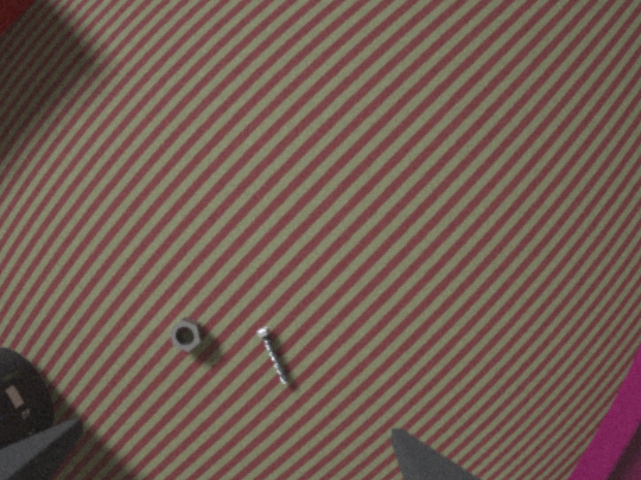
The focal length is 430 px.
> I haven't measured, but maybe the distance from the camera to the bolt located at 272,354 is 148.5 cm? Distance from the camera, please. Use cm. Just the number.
22.9
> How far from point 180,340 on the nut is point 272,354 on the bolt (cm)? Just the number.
5.2
